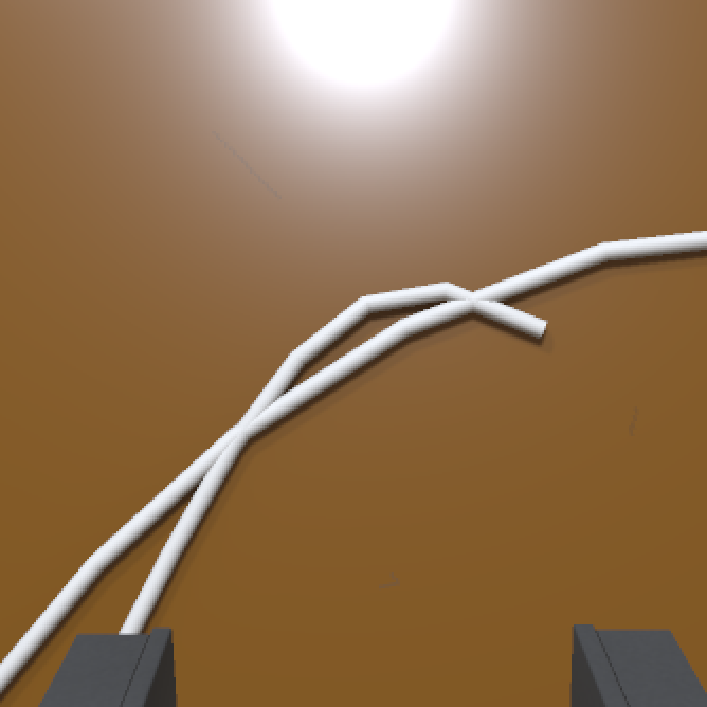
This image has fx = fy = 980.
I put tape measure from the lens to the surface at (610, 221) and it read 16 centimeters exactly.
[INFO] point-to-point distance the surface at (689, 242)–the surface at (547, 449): 4 centimeters
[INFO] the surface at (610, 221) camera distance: 16 centimeters
